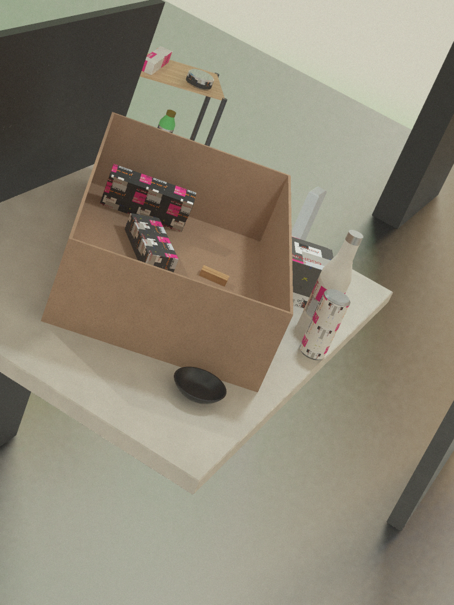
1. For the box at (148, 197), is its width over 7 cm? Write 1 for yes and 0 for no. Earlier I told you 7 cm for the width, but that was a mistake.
1
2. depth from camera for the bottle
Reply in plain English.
About 232 cm from the camera.
